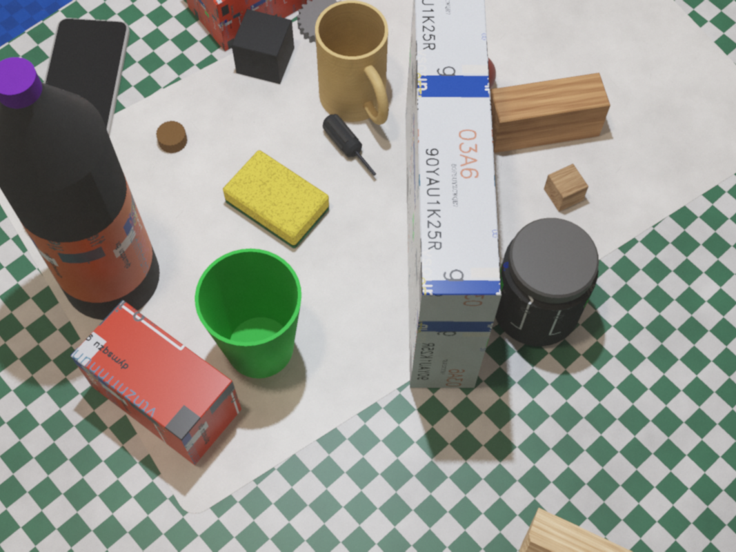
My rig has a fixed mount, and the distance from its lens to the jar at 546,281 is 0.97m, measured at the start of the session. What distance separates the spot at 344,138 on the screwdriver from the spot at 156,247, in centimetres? 22.8
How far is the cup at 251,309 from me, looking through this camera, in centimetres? 106.3
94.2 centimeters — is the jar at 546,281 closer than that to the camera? nope
